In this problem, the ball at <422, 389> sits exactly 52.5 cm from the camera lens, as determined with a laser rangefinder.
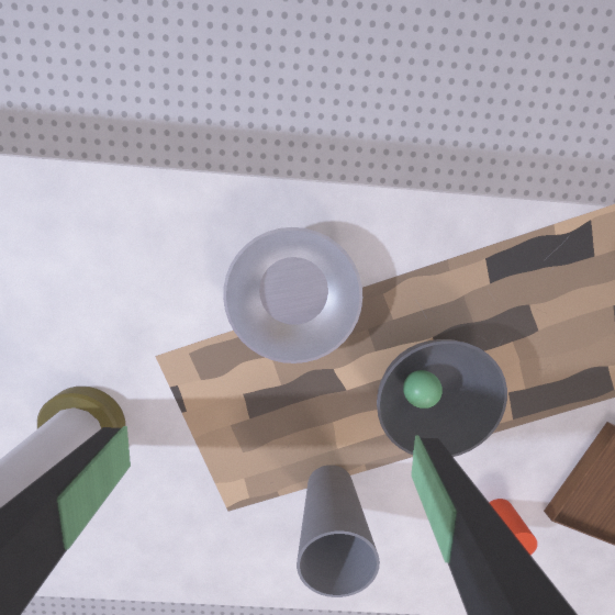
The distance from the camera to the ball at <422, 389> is 52.5 cm.
